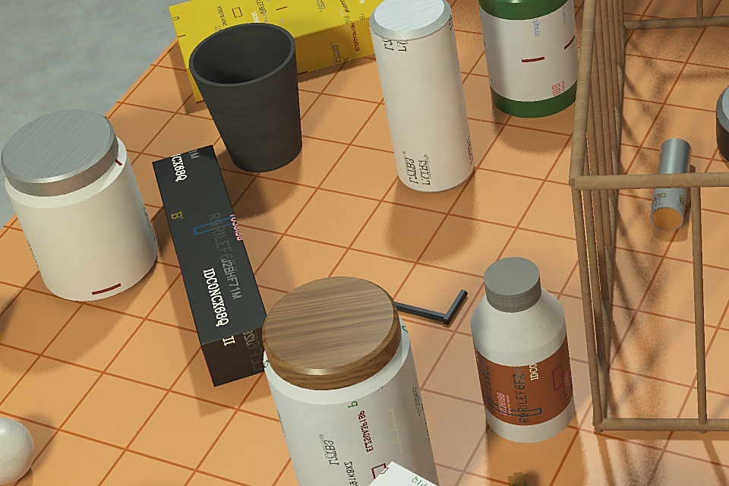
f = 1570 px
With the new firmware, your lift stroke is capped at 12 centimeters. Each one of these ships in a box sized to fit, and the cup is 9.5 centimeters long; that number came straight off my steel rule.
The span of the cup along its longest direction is 9.5 centimeters.
